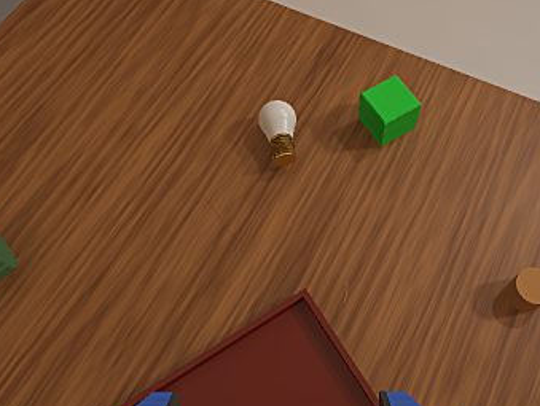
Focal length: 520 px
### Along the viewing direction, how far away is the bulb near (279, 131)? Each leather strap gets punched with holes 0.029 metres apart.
The distance from the camera to the bulb near (279, 131) is 0.298 metres.

